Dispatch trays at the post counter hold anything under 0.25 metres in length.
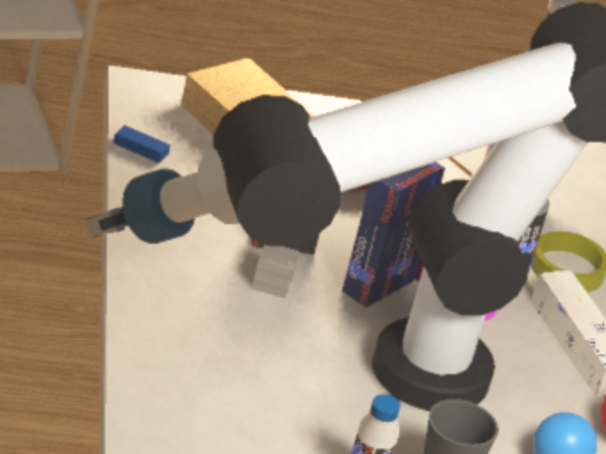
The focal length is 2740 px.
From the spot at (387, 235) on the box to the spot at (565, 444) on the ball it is 0.33 metres.
